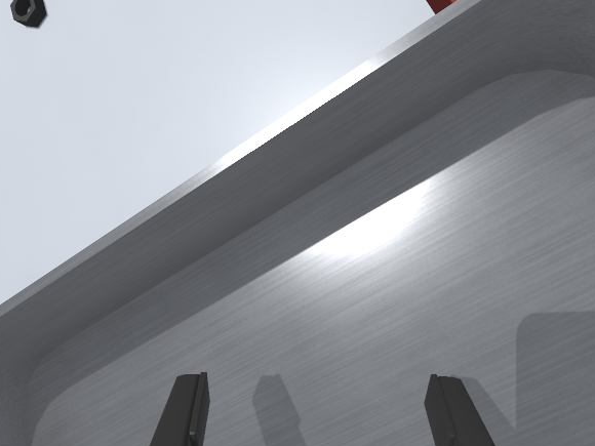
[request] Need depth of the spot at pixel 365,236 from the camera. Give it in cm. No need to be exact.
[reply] about 18 centimetres
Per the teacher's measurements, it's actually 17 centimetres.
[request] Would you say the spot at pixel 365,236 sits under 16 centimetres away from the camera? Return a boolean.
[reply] false
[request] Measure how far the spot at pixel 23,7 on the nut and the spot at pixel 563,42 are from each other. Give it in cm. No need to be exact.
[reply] about 21 centimetres
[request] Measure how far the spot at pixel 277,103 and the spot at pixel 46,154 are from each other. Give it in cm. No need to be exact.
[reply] about 10 centimetres
